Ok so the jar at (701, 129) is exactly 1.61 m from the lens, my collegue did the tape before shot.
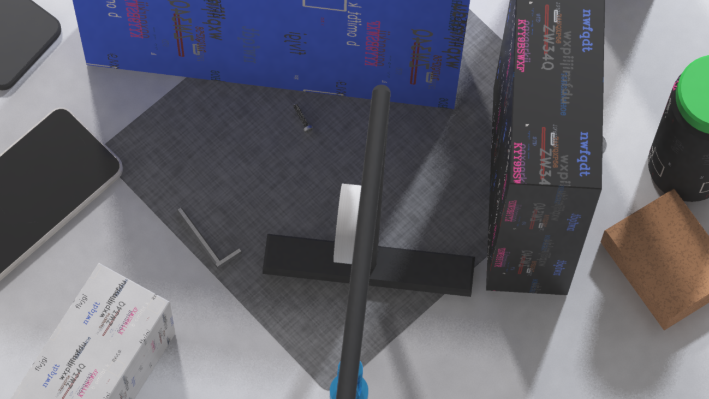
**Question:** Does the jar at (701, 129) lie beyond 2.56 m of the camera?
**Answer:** no

